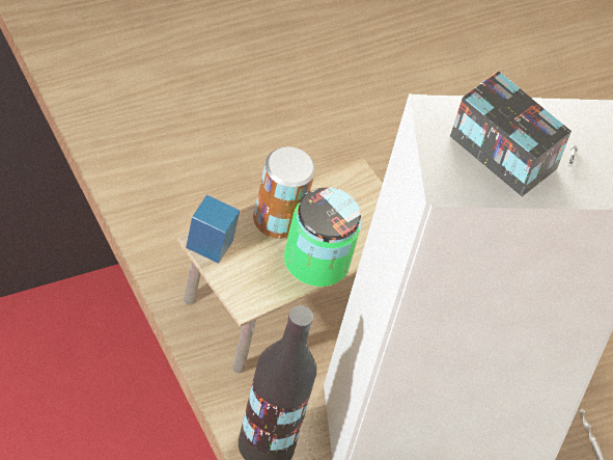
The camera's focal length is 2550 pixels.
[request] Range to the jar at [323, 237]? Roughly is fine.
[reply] approximately 11 ft
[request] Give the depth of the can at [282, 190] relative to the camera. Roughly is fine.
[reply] approximately 11 ft
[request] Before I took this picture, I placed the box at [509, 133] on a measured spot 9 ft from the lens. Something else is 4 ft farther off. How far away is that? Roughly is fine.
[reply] 13 ft
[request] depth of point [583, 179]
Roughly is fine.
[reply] approximately 9 ft
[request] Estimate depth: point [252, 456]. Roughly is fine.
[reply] approximately 11 ft
